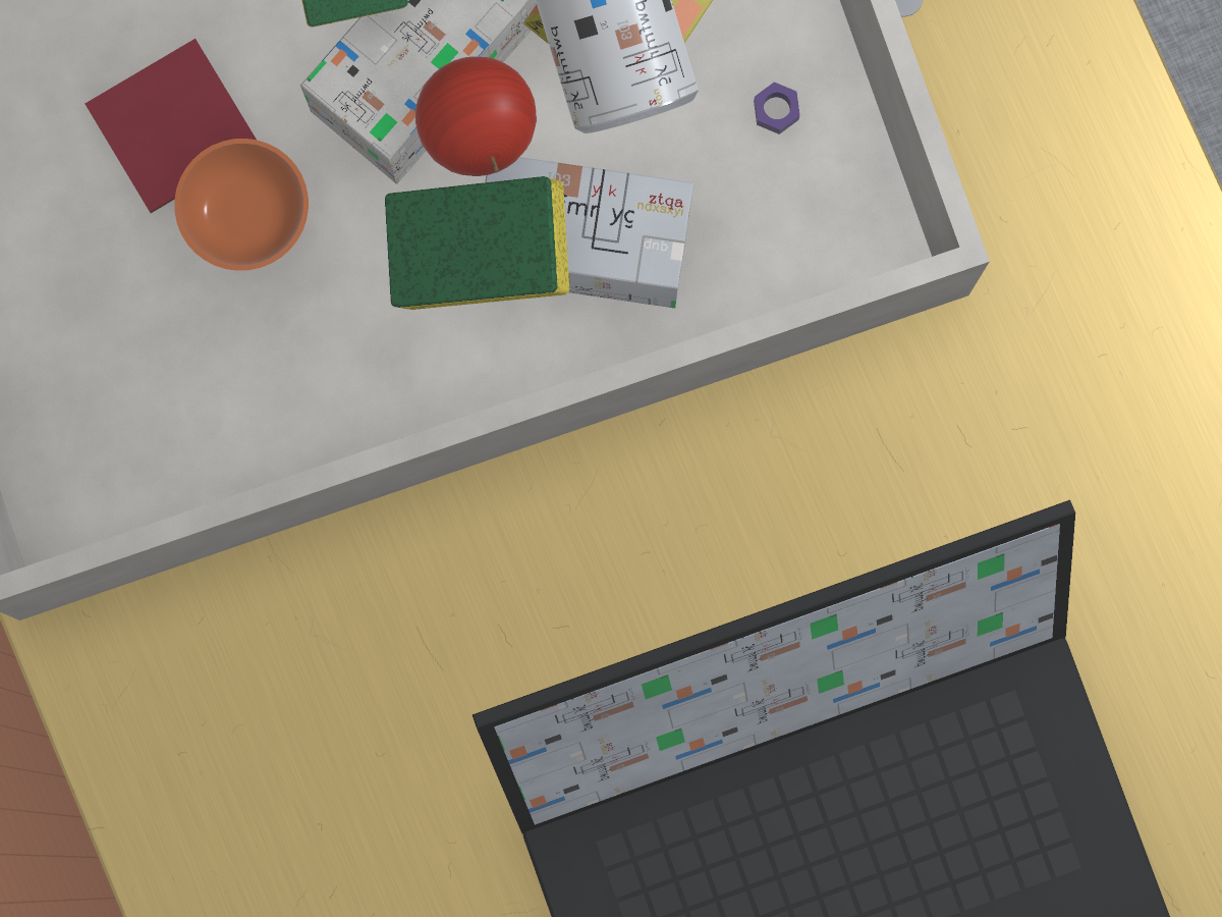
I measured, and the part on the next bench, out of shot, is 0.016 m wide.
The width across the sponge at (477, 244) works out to 0.07 m.
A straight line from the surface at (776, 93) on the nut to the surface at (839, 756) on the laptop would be 0.4 m long.
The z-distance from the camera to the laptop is 2.09 m.
